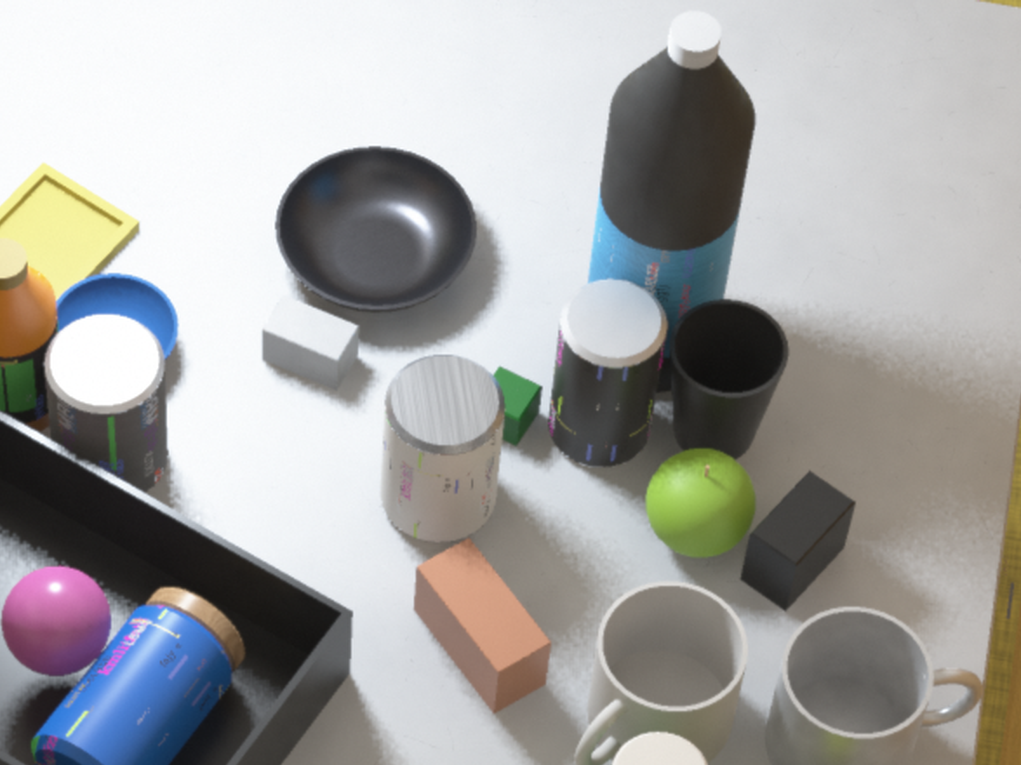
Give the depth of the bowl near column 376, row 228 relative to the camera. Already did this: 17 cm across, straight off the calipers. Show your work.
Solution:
True size = 17.0 cm (given)
Edge pixels: (275, 229), (475, 229)
Size in pixels = 475 − 275 = 200 px
Focal length ≈ 3790 px
Depth = focal length × true size ÷ size in pixels = 3790 × 17.0 ÷ 200 = 322.1 cm
